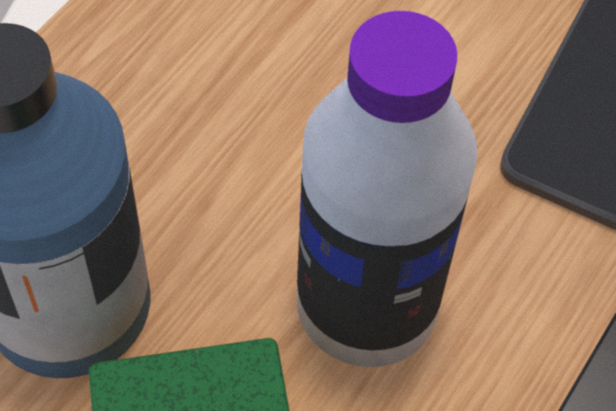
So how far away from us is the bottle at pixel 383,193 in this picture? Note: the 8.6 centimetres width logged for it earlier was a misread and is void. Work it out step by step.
Real size ≈ 5.2 cm
Edges: (301, 184), (468, 193)
Size in the image = √((468 − 301)² + (193 − 184)²) = 167 px
Focal length ≈ 1260 px
Distance from the camera = focal length × real size / size in the image = 1260 × 5.2 / 167 = 39.2 cm
